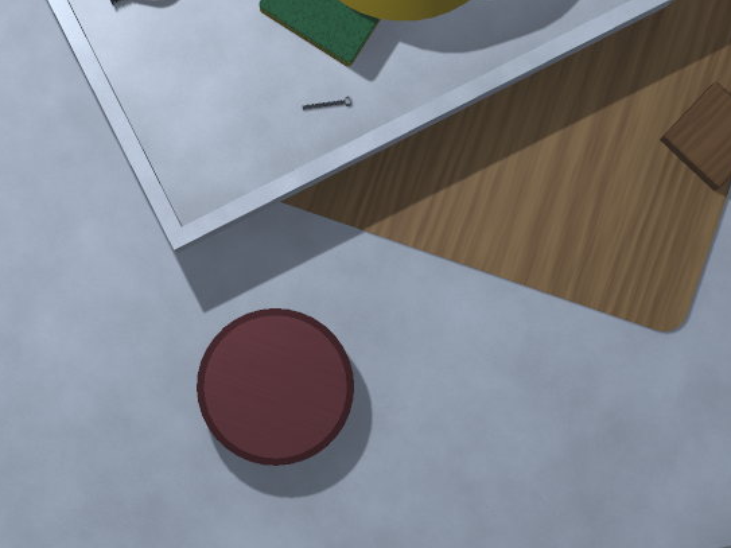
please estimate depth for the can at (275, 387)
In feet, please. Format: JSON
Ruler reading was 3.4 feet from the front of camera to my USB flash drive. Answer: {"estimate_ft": 8.7}
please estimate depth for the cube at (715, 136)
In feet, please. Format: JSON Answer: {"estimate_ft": 8.7}
